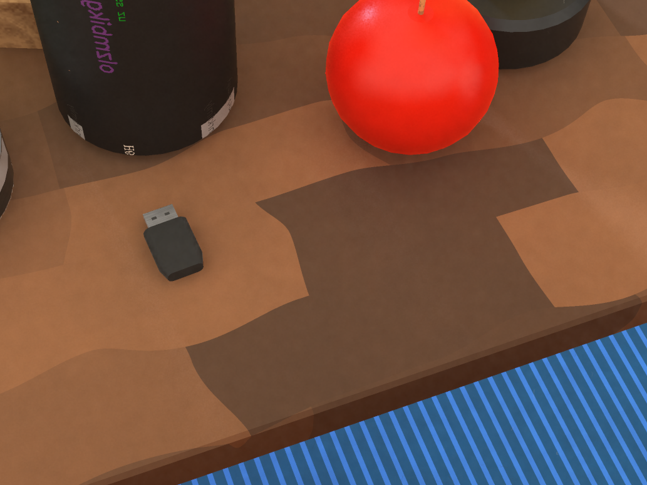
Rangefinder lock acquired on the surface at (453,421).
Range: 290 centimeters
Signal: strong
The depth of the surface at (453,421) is 290 centimeters.
